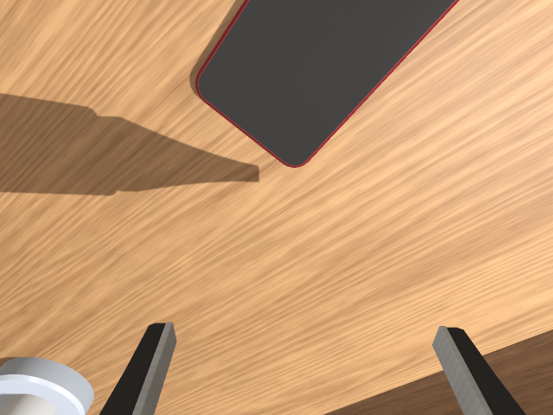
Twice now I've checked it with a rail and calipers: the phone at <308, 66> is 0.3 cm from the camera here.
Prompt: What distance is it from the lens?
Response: It looks closer to 16 cm, so I'd double-check that 0.3 cm.

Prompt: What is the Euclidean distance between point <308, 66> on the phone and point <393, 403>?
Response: 162.7 cm

